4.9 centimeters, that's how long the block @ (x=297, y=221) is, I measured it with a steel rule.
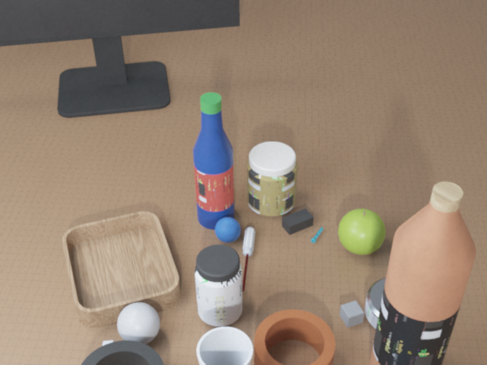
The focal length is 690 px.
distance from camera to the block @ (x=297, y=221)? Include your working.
Actual span ≈ 4.9 cm (your figure)
Opposite edges: (283, 227), (312, 216)
Apparent span = sqrt((312 - 283)^2 + (227 - 216)^2) = 31 px
Depth = focal length * actual span / apparent span = 690 * 4.9 / 31 = 109.1 cm
